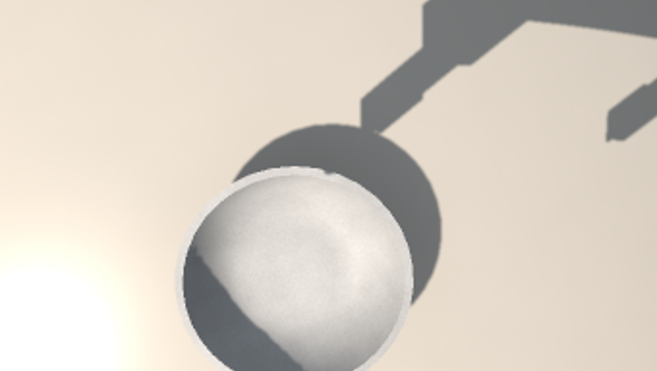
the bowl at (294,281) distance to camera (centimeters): 23
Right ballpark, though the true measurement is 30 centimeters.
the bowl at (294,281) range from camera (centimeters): 30
